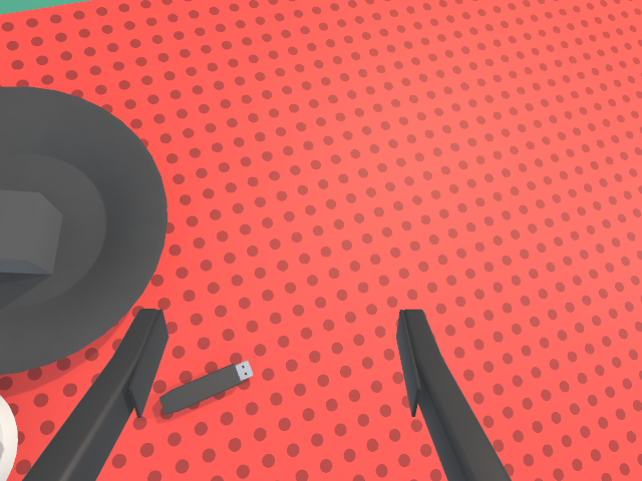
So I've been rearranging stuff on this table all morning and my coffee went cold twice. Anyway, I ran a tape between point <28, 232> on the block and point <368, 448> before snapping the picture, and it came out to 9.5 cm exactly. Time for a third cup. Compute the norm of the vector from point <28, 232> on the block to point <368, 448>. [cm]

9.5 cm

